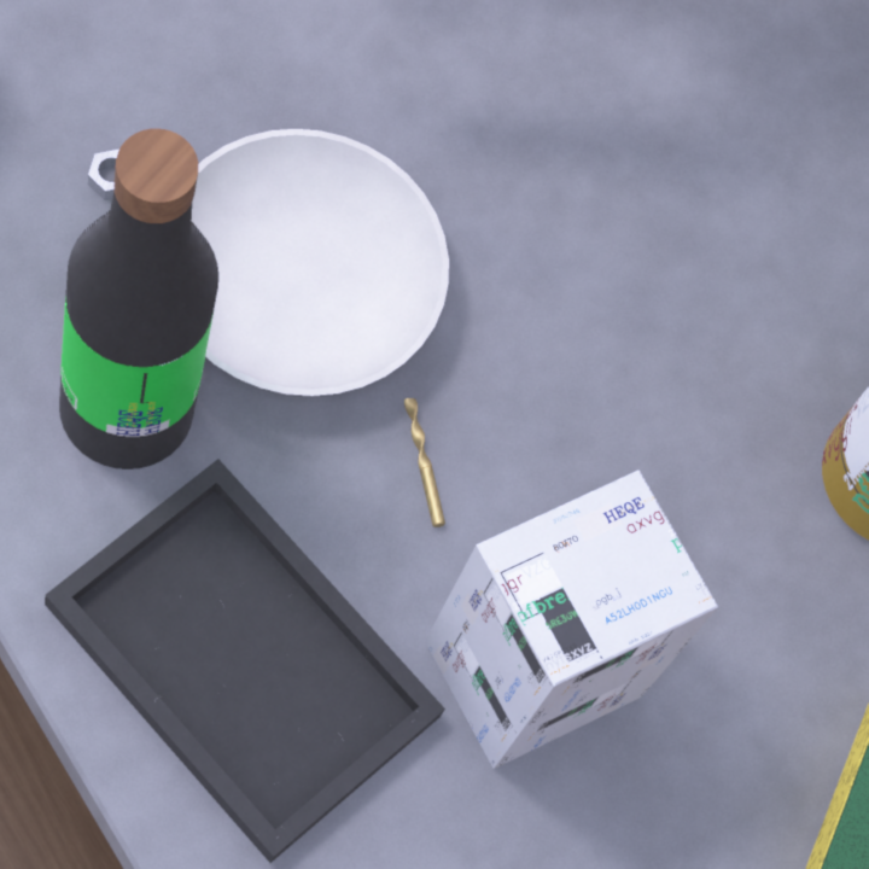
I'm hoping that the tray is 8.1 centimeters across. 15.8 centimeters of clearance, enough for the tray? yes
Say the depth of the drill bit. ~113.9 centimeters
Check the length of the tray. ~14.7 centimeters
